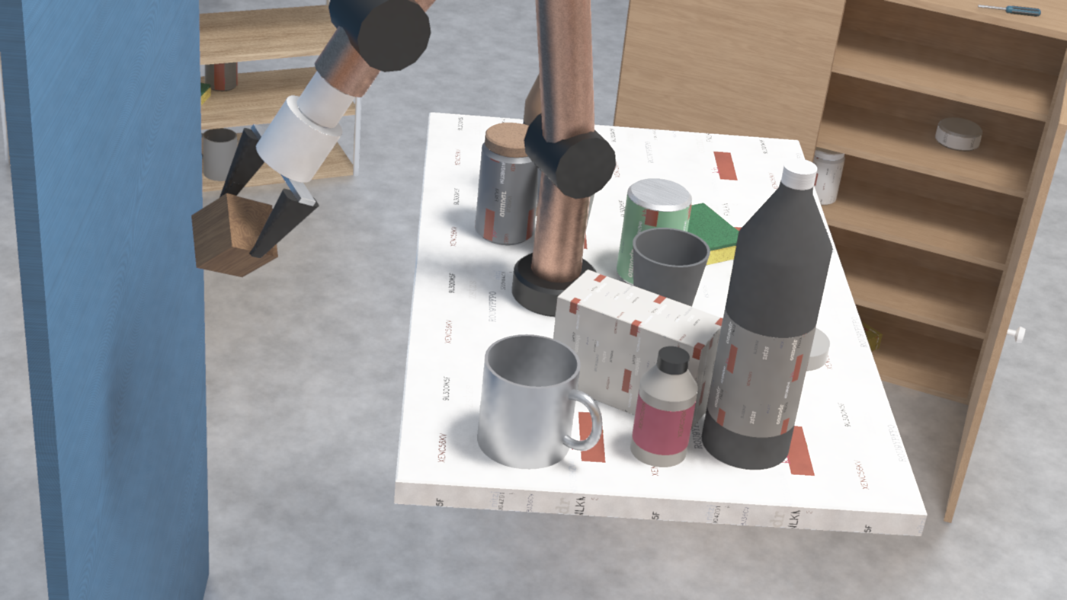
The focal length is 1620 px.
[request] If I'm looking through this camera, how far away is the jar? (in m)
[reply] The depth is 1.86 m.
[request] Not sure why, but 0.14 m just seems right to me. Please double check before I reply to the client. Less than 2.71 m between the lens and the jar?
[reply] Yes
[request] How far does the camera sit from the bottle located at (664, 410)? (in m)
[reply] Its depth is about 1.54 m.
